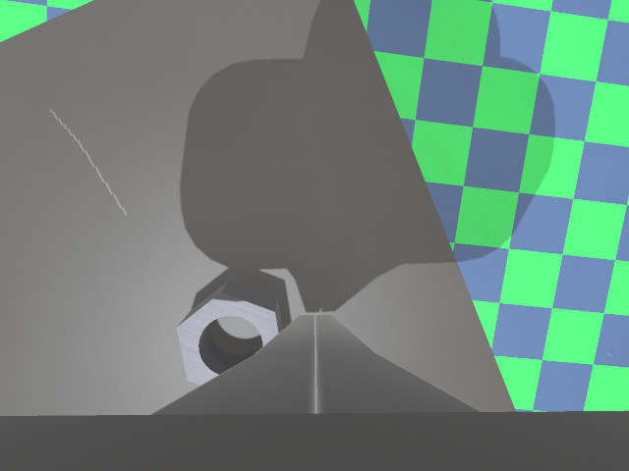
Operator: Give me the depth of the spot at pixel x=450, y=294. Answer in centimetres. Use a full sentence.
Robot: The z-distance from the camera to the spot at pixel x=450, y=294 is 17.4 cm.
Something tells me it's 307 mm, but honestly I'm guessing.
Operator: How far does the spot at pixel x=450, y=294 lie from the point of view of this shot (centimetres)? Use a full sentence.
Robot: The spot at pixel x=450, y=294 is at a depth of 17.4 cm.
